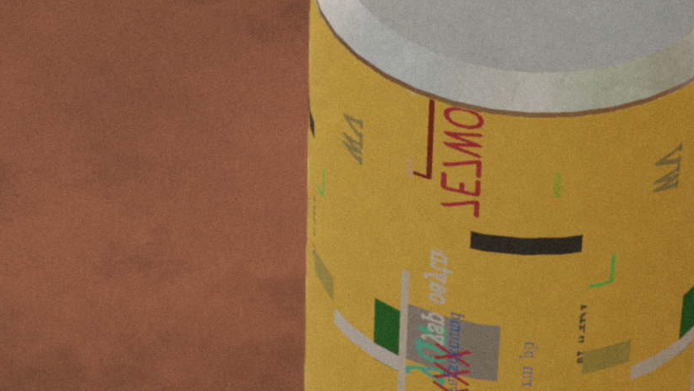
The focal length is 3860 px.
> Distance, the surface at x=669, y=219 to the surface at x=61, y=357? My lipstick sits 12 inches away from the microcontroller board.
That's roughly 5.9 inches.
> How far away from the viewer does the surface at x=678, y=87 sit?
It's roughly 21.8 inches from the lens.
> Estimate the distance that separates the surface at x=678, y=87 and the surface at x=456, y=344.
About 2.2 inches, straight-line.
